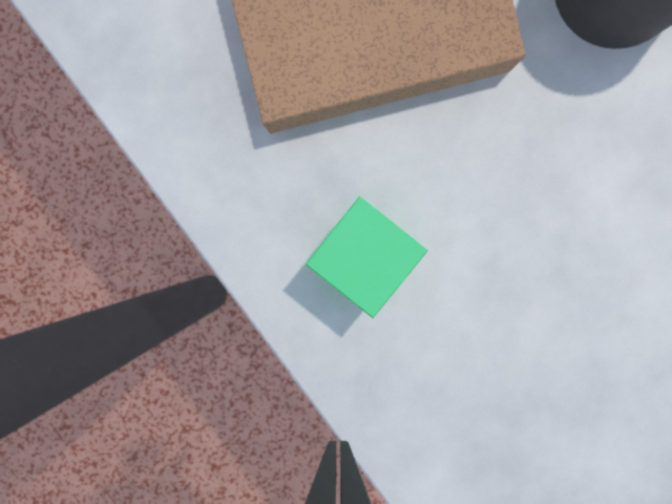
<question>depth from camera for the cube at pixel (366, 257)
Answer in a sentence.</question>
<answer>I'd estimate 22.7 cm.</answer>
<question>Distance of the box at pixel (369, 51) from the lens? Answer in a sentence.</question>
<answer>The depth is 24.3 cm.</answer>
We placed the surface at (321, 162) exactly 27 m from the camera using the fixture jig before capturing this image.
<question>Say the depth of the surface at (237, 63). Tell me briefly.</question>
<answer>Looks like 27 cm.</answer>
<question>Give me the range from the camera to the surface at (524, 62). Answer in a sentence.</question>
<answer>That's 26.5 cm.</answer>
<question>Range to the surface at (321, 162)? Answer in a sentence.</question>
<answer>It looks closer to 27.2 cm, so I'd double-check that 27 m.</answer>
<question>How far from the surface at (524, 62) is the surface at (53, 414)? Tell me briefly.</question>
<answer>Around 128.3 cm, point to point.</answer>
